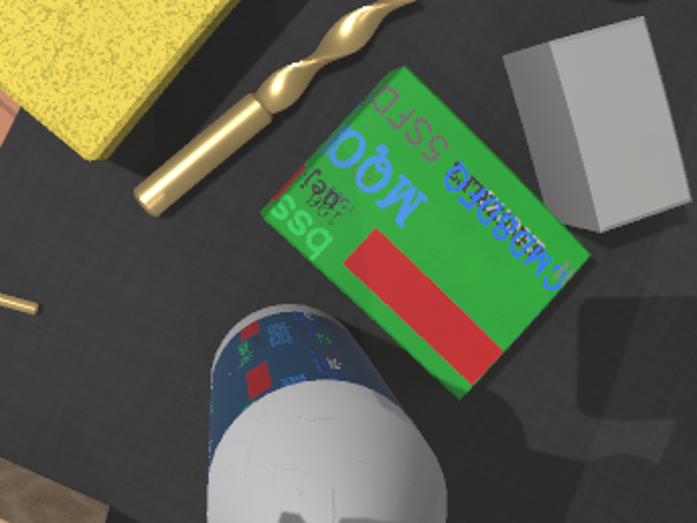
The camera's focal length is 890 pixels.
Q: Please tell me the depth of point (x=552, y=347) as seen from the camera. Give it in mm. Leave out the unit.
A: 331
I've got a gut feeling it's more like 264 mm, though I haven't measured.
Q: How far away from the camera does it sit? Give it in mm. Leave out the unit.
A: 331
